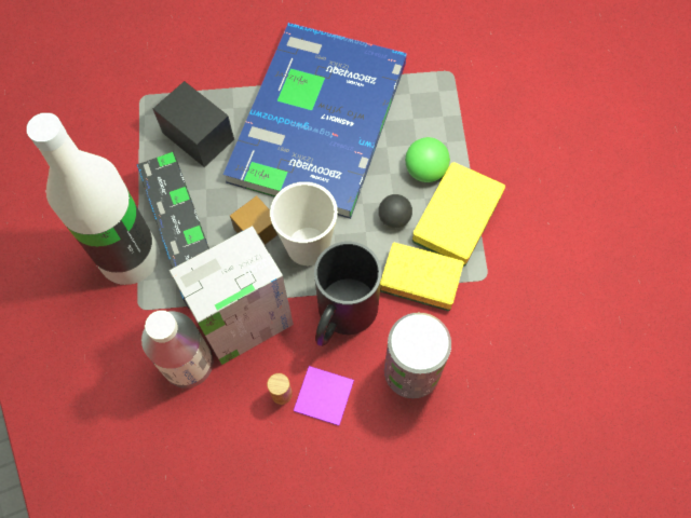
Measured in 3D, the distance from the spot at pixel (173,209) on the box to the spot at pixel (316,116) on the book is 23 centimeters.
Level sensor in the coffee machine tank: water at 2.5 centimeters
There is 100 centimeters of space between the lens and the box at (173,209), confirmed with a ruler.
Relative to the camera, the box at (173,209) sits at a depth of 100 centimeters.
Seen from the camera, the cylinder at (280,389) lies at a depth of 90 centimeters.
